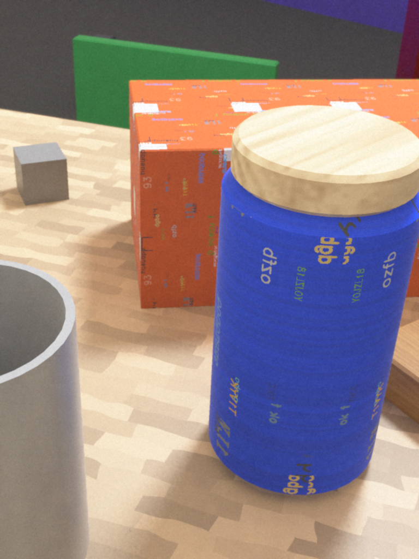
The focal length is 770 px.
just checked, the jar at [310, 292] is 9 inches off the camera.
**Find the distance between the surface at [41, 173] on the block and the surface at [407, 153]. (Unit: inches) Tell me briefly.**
I get 10.9 inches.

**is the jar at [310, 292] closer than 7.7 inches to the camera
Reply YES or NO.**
NO

